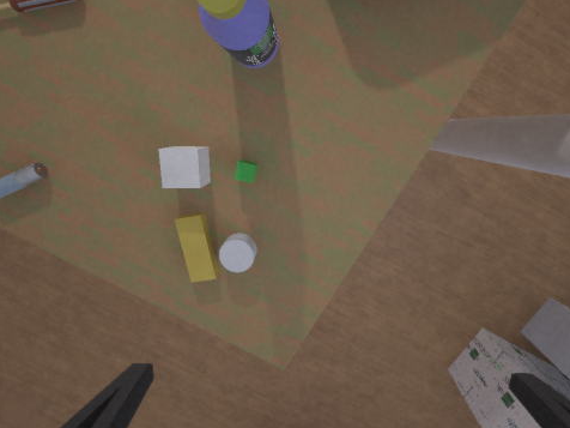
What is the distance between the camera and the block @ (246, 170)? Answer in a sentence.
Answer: The block @ (246, 170) sits about 343 millimetres away.
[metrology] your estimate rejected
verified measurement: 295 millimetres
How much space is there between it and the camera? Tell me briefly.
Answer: Depth: 295 millimetres.
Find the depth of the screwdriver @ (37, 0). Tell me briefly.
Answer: Depth: 275 millimetres.
